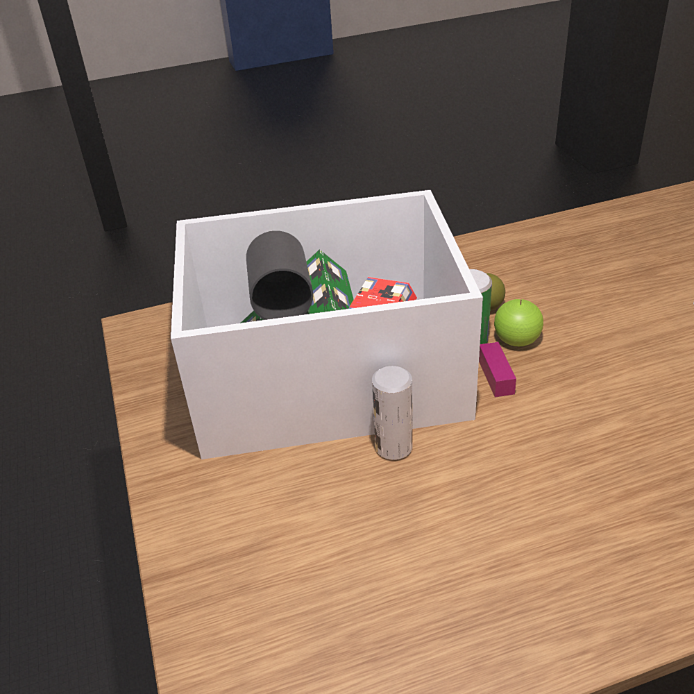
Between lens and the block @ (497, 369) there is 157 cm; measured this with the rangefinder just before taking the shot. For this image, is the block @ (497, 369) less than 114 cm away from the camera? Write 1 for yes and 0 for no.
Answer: 0
